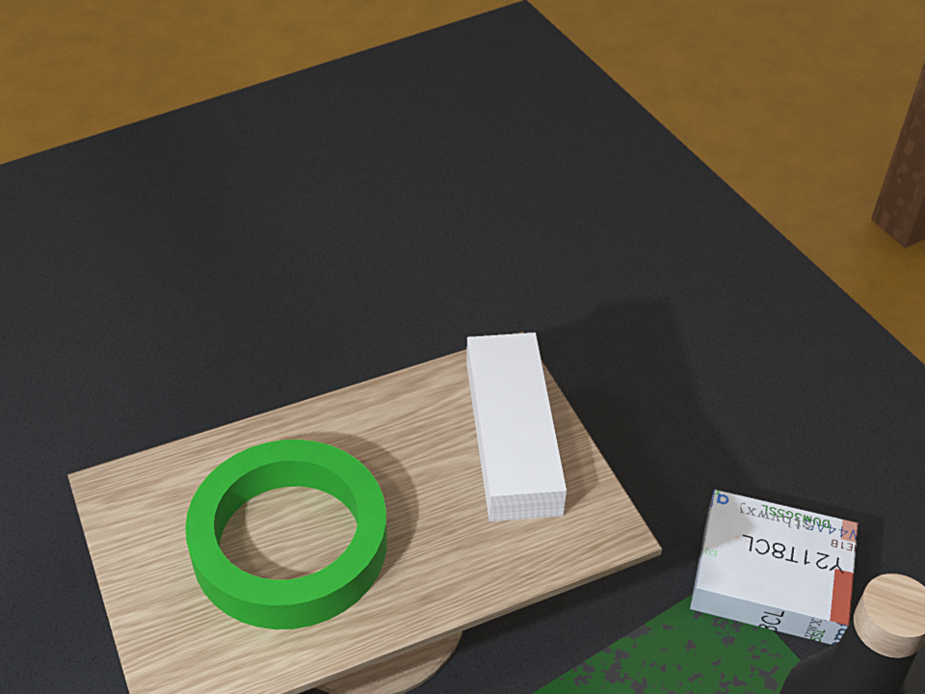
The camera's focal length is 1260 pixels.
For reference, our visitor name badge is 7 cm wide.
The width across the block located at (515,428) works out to 4.3 cm.
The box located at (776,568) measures 9.2 cm across.
